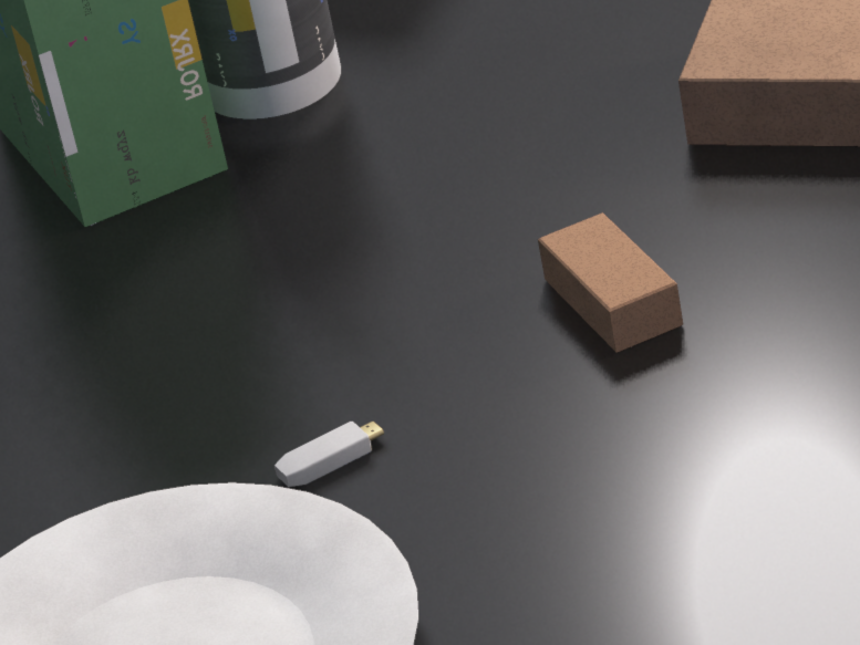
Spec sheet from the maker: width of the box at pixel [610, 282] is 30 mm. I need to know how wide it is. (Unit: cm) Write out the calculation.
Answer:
Physical size ~ 3.0 cm (your figure)
There's nothing to calculate: the width is 3.0 cm.
